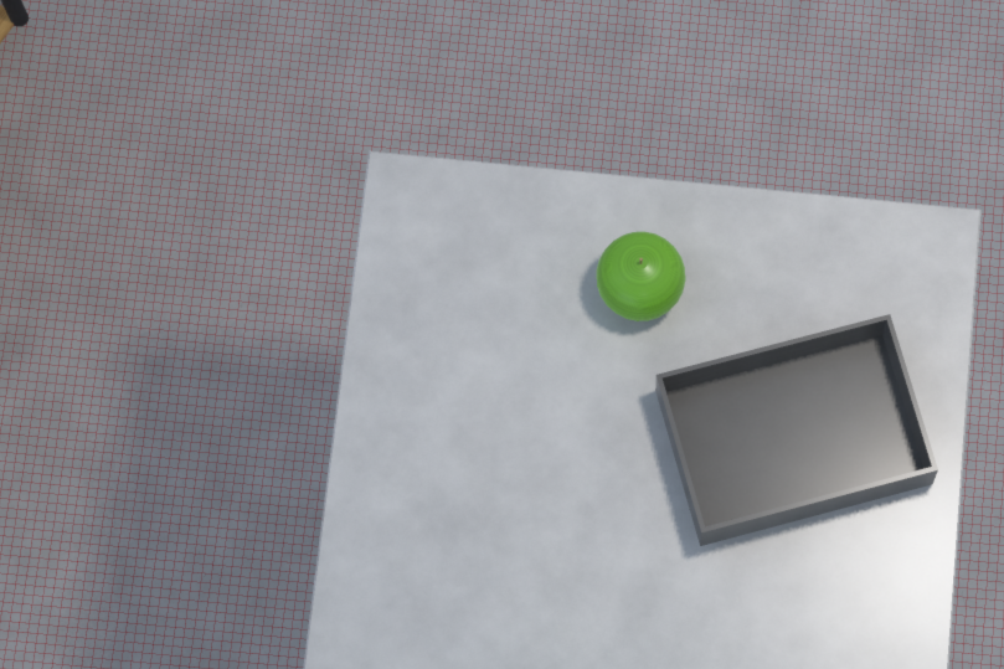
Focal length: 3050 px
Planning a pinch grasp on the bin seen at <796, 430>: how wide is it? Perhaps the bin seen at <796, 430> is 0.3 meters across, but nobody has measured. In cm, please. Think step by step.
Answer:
Distance from the camera ~ 279.3 cm
Edges: (675, 461), (915, 397)
Size in the image = sqrt((915 - 675)**2 + (461 - 397)**2) = 248 px
Real size = distance from the camera * size in the image / focal length = 279.3 * 248 / 3050 = 22.7 cm
